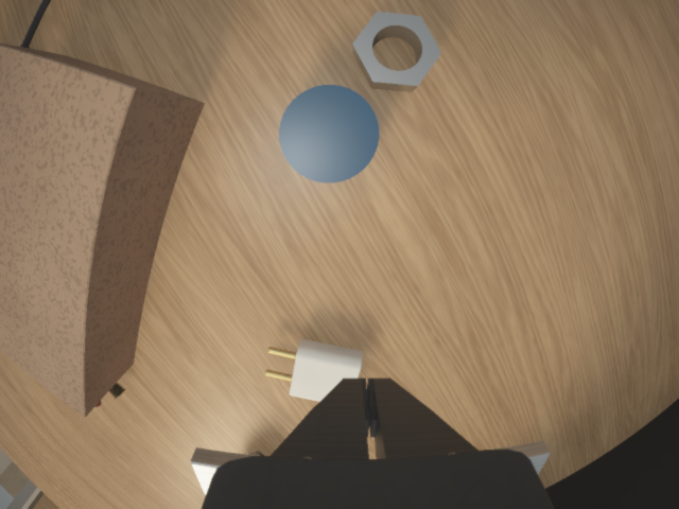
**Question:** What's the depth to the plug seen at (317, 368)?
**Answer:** Around 20.6 centimetres

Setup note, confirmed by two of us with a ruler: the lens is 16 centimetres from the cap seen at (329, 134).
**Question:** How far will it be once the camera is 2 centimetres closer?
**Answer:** 14 centimetres

